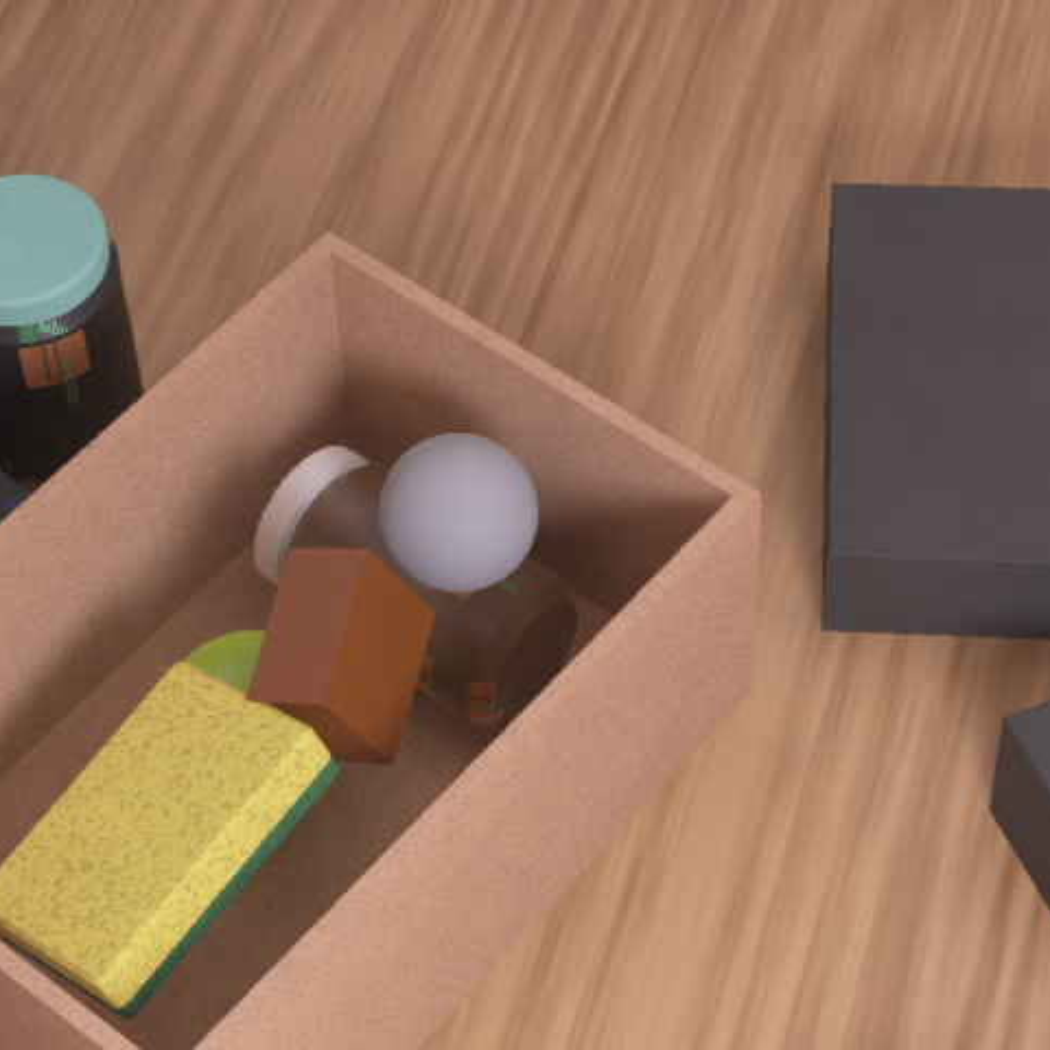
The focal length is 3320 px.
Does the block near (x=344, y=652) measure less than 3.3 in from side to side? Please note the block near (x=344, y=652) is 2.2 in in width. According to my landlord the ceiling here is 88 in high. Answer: yes
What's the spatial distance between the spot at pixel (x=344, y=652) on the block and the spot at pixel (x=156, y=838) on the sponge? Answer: The segment joining the spot at pixel (x=344, y=652) on the block and the spot at pixel (x=156, y=838) on the sponge has a length of 3.5 in.
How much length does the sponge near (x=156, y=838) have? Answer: The span of the sponge near (x=156, y=838) along its longest direction is 4.4 in.
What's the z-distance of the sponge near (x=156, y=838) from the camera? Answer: The z-distance from the camera to the sponge near (x=156, y=838) is 43.2 in.
